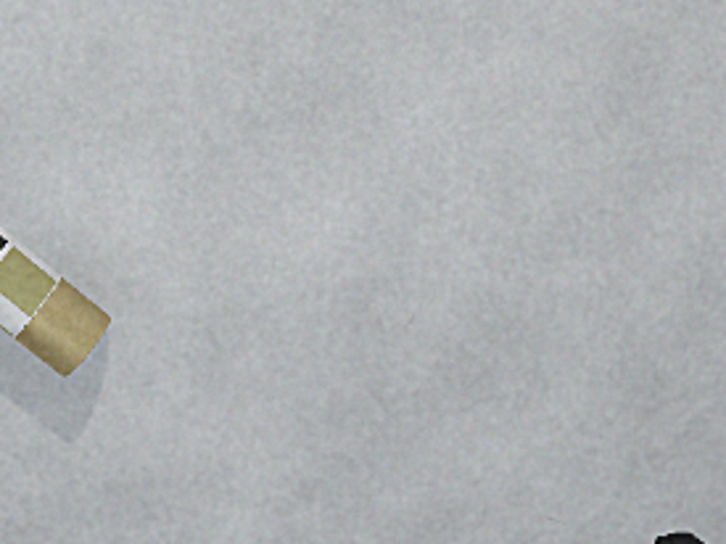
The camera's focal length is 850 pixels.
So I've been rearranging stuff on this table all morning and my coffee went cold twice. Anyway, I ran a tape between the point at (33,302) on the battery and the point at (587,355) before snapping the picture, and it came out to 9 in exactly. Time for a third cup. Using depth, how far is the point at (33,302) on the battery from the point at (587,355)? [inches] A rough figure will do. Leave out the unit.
9
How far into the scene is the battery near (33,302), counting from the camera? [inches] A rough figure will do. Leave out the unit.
11
